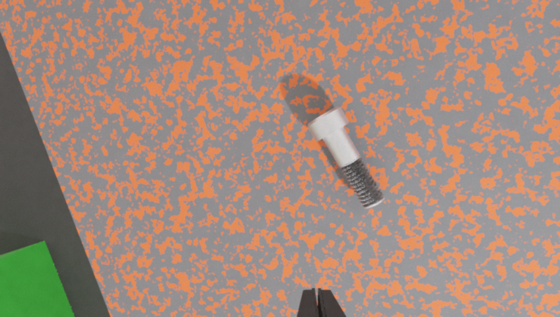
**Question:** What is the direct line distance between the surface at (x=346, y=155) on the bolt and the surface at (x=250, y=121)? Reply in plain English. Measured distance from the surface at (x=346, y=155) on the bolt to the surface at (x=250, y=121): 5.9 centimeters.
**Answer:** Straight-line distance, the surface at (x=346, y=155) on the bolt to the surface at (x=250, y=121): 5.9 centimeters.

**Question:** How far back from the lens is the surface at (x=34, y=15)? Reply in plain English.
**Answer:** The depth of the surface at (x=34, y=15) is 20.6 centimeters.

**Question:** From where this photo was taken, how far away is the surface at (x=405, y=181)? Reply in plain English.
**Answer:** The depth of the surface at (x=405, y=181) is 17.4 centimeters.

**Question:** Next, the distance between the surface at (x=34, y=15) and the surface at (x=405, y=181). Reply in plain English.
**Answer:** The segment joining the surface at (x=34, y=15) and the surface at (x=405, y=181) has a length of 24.8 centimeters.

